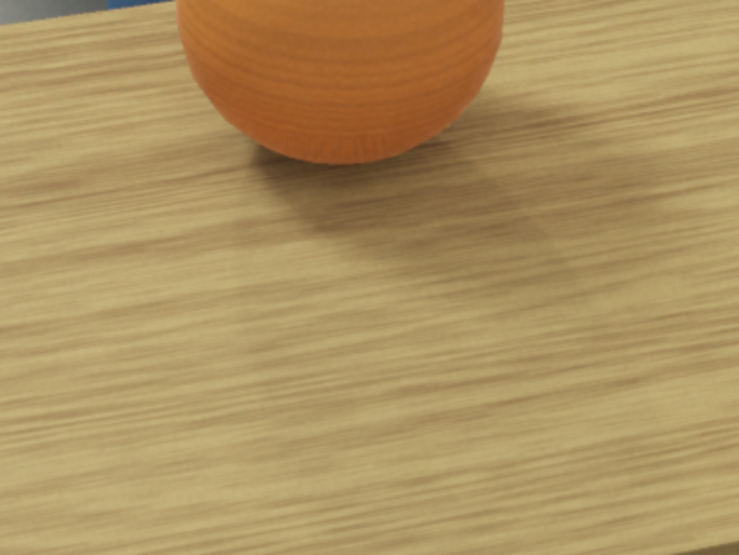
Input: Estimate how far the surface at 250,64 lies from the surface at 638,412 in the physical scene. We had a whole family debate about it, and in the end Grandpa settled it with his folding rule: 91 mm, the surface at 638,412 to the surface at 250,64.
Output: 91 mm
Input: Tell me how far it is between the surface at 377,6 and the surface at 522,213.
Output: approx. 50 mm
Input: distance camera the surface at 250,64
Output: approx. 457 mm
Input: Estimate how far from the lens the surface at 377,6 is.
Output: approx. 450 mm
